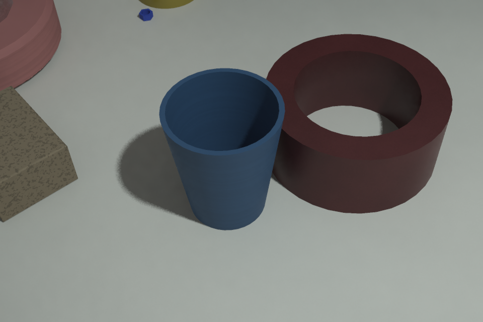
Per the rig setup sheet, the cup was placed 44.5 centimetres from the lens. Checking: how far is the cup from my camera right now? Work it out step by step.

Depth = 44.5 cm (given)
There's nothing to calculate: the depth is 44.5 cm.
